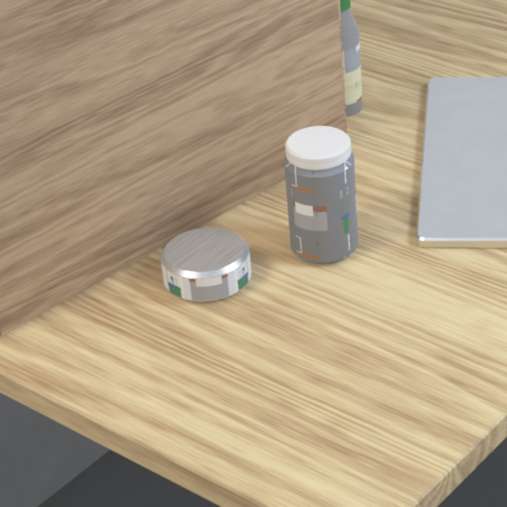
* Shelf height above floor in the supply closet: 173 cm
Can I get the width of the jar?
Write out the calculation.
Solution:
Depth ≈ 150.4 cm
Endpoints: (287, 196), (356, 193)
Size in pixels = √((356 − 287)² + (196 − 193)²) = 69 px
Focal length ≈ 1580 px
Actual size = depth × size in pixels / focal length = 150.4 × 69 / 1580 = 6.6 cm
